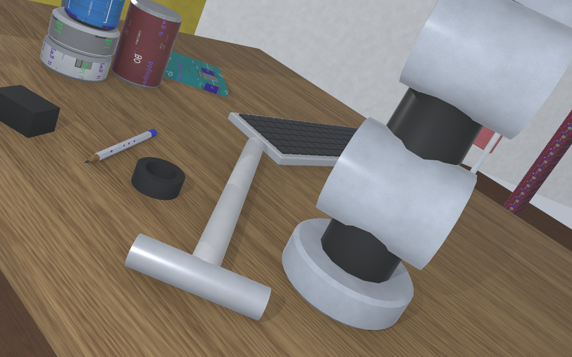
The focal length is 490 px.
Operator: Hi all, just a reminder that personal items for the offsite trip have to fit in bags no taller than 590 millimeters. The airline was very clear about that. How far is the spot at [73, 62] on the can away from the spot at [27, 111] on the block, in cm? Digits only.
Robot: 18.1
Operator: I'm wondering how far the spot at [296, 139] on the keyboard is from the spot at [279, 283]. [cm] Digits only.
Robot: 34.8
